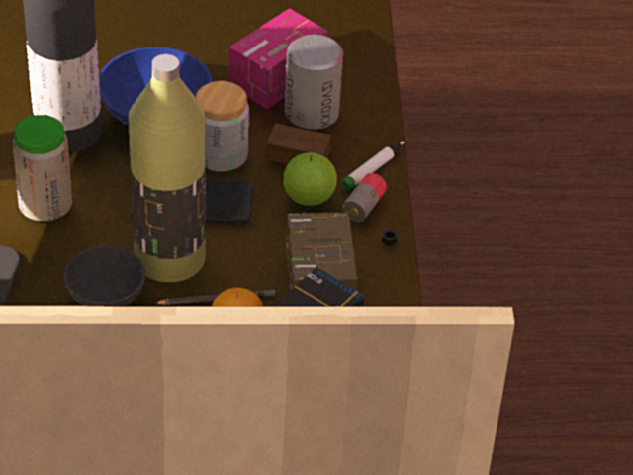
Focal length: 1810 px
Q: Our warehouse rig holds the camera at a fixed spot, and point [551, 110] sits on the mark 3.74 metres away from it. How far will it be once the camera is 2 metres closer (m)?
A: 1.74 metres
